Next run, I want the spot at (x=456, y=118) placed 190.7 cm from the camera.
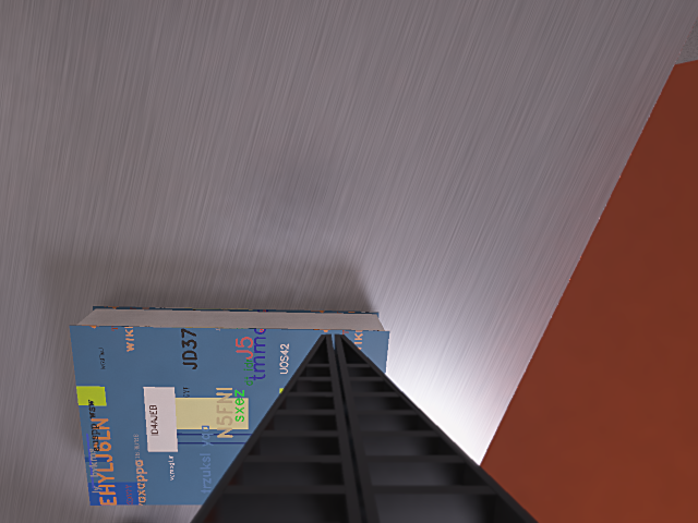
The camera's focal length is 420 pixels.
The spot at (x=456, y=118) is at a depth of 27.6 cm.
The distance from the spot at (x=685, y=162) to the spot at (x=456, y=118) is 52.8 cm.
